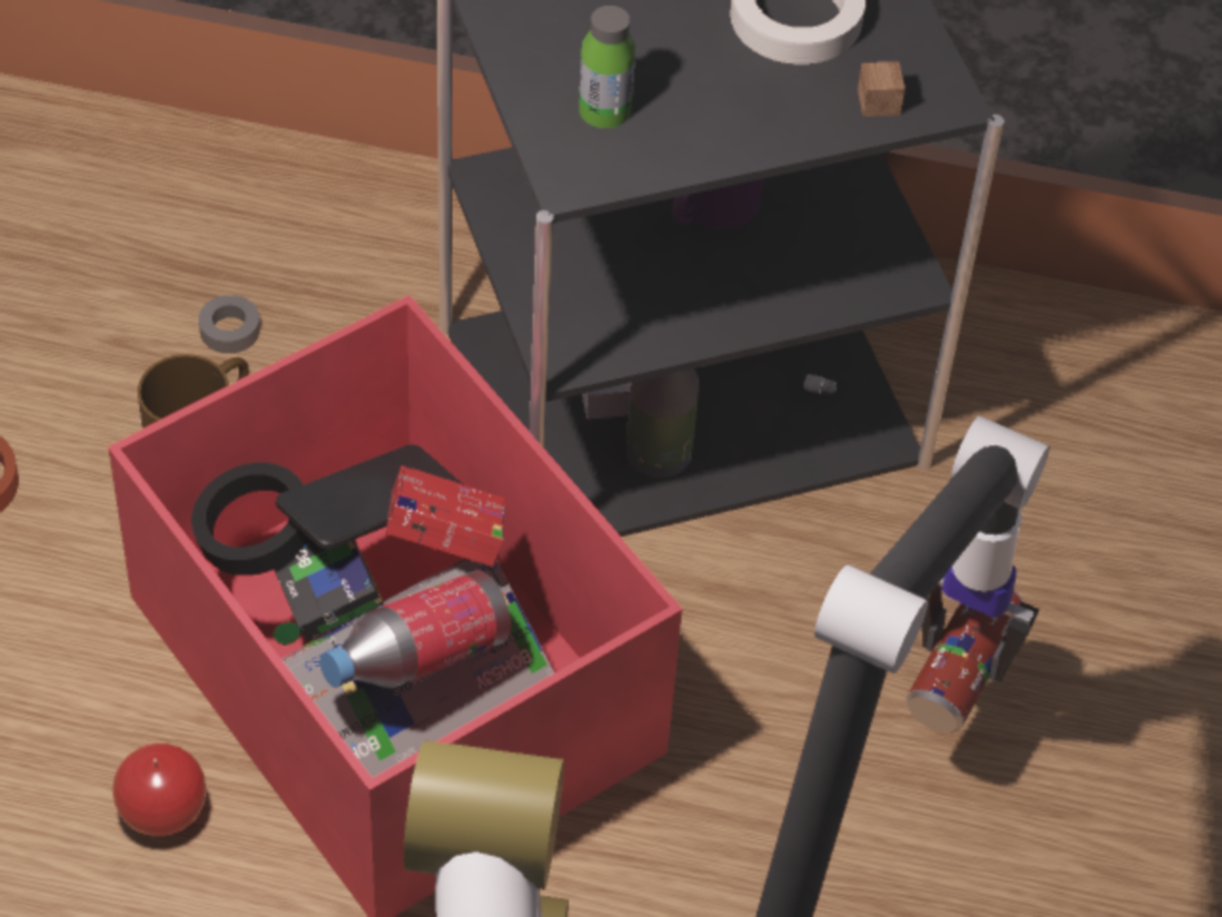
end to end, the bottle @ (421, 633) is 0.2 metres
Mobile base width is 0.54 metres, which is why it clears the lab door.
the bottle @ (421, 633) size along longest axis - 0.2 metres
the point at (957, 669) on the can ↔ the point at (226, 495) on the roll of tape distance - 0.78 metres
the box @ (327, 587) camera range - 3 metres
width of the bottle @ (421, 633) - 0.08 metres
